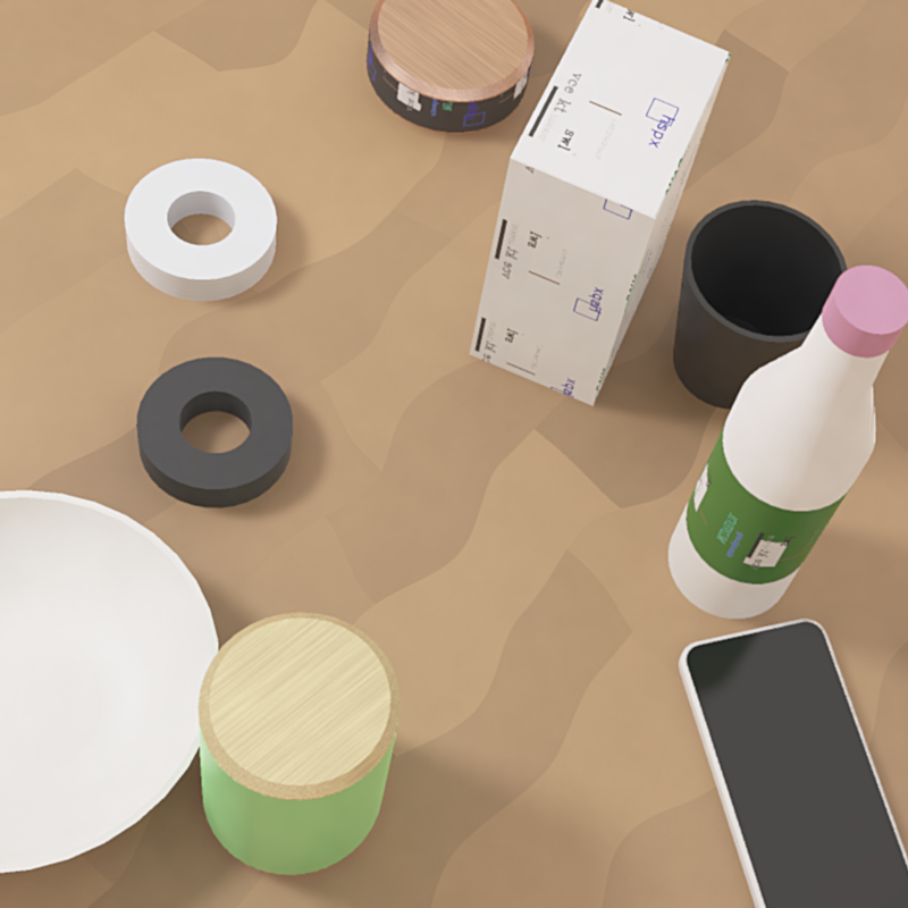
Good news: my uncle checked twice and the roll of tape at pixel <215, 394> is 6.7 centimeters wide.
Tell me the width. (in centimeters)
6.7 centimeters

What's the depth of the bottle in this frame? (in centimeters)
72.6 centimeters

